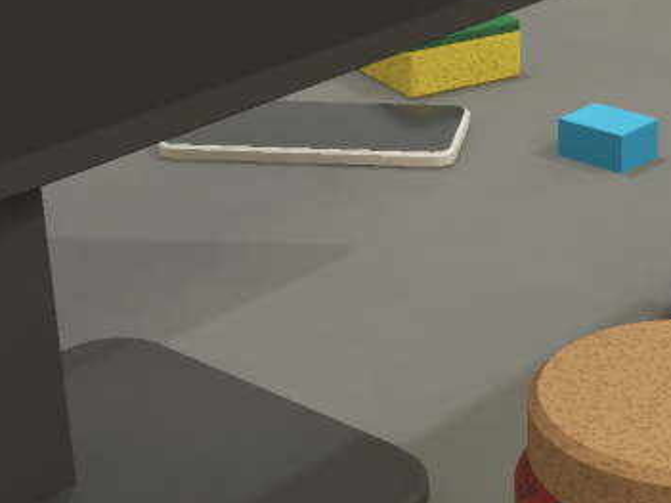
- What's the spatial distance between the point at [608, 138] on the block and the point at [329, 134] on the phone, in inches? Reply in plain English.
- Straight-line distance, the point at [608, 138] on the block to the point at [329, 134] on the phone: 5.4 inches.
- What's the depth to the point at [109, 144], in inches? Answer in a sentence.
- The point at [109, 144] is at a depth of 20.3 inches.
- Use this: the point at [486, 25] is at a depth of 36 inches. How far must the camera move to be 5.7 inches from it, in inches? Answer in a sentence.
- That would be 30.3 inches.
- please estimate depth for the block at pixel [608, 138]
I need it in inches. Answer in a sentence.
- Seen from the camera, the block at pixel [608, 138] lies at a depth of 31.4 inches.
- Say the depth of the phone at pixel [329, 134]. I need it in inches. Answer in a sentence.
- Along the camera's viewing axis, the phone at pixel [329, 134] is 33.1 inches out.
